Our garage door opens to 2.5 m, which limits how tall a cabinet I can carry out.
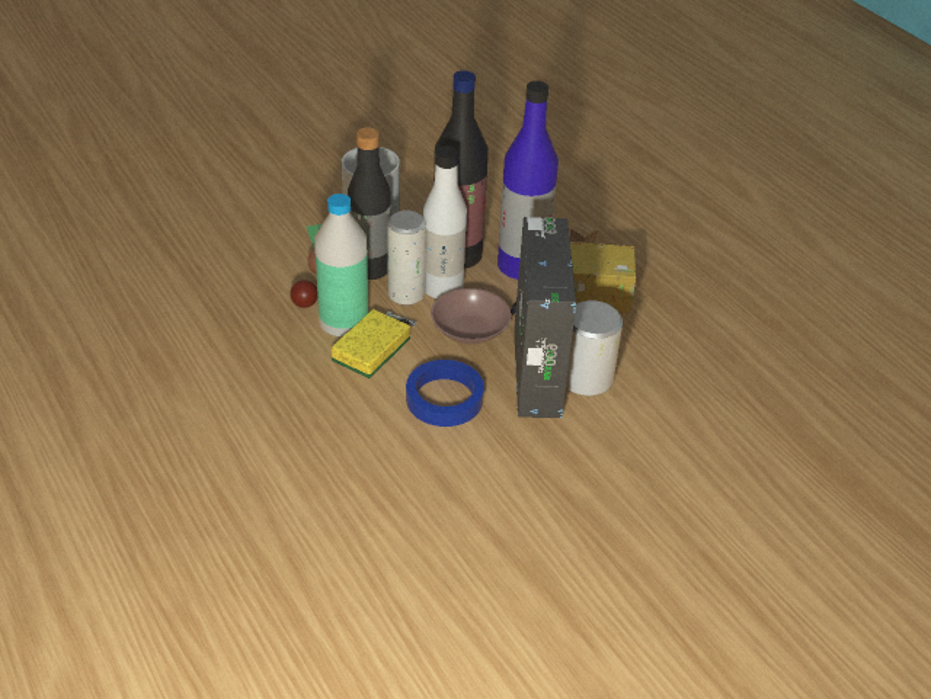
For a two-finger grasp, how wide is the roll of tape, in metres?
approximately 0.1 m
